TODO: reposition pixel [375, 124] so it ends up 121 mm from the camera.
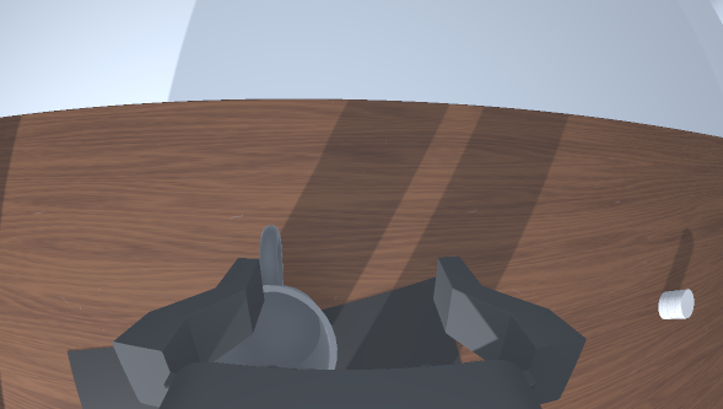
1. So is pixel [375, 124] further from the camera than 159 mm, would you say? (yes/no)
Yes
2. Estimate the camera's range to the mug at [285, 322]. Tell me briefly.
Roughly 255 mm from the viewpoint.
